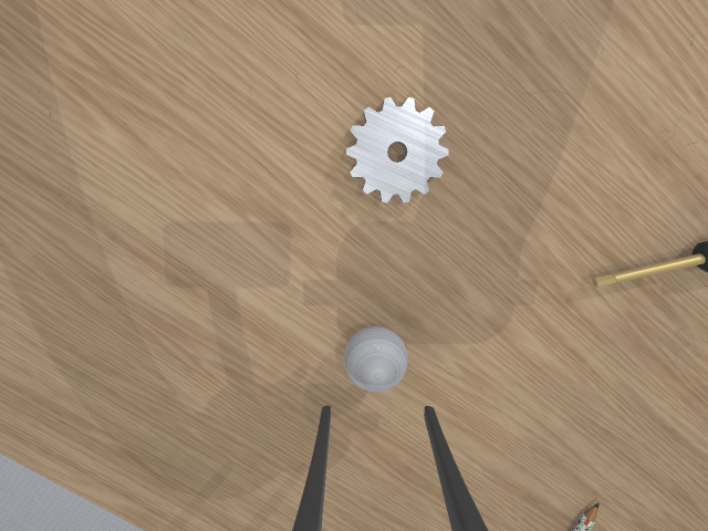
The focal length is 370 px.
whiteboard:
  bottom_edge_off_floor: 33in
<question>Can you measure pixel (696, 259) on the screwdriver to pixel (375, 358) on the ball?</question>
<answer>Approximately 7.1in.</answer>
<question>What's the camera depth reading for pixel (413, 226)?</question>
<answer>Approximately 8.1in.</answer>
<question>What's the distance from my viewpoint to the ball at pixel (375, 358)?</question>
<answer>Approximately 7.5in.</answer>
